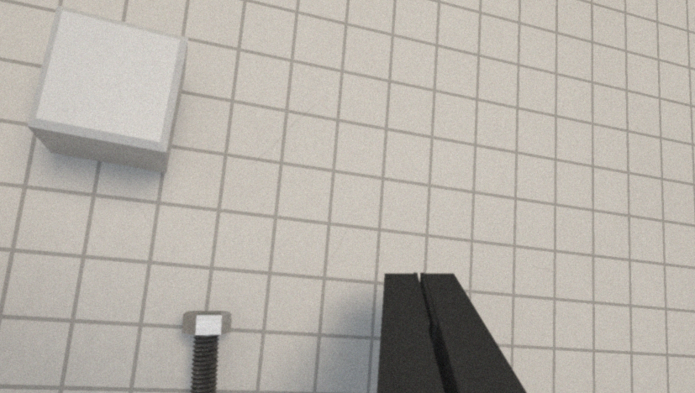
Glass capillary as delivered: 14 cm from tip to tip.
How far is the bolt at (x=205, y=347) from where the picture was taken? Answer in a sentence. Along the camera's viewing axis, the bolt at (x=205, y=347) is 12 cm out.
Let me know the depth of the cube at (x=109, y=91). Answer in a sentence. Relative to the camera, the cube at (x=109, y=91) sits at a depth of 10 cm.
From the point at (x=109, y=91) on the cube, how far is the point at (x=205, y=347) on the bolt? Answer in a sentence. Between the point at (x=109, y=91) on the cube and the point at (x=205, y=347) on the bolt, the distance is 6 cm.
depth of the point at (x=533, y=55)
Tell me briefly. The point at (x=533, y=55) is at a depth of 17 cm.
